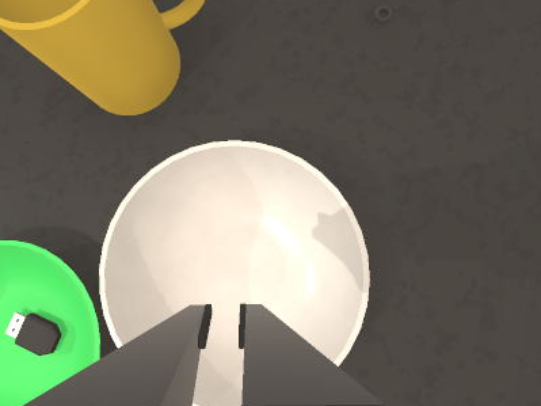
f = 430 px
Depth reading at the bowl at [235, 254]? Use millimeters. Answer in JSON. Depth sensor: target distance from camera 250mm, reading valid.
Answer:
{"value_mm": 250}
